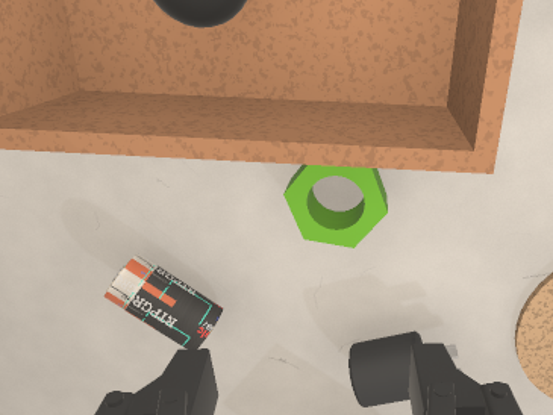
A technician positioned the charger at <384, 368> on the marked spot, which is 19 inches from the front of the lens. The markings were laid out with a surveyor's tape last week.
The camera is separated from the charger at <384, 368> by 19 inches.
